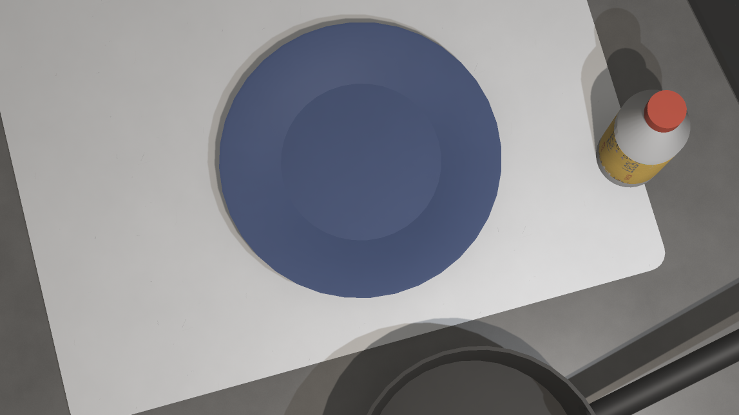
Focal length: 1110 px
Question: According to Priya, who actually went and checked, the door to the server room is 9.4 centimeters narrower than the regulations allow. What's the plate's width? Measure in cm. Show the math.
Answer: Distance ≈ 97.6 cm
Endpoints: (219, 160), (500, 160)
Span in pixels = 500 - 219 = 281 px
Real span = distance · span in pixels / focal length = 97.6 · 281 / 1110 = 24.7 cm
